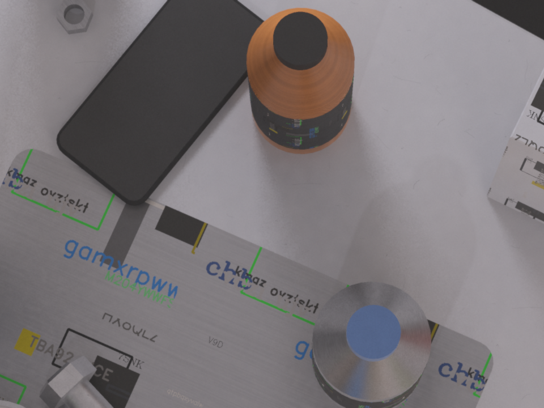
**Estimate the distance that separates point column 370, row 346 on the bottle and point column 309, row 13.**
0.19 m

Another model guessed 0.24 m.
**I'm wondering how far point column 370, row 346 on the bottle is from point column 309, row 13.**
0.19 m

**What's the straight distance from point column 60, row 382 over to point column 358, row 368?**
0.19 m

